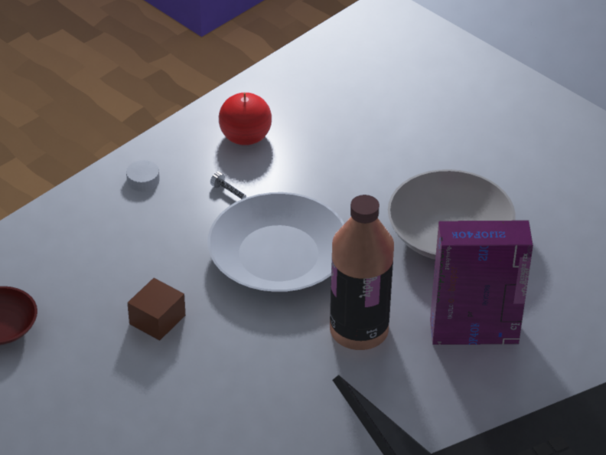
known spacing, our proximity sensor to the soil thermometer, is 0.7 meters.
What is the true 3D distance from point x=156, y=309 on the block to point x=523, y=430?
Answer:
0.42 meters
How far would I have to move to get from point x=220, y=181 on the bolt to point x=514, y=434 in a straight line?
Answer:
0.5 meters
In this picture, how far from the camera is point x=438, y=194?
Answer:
2.01 meters
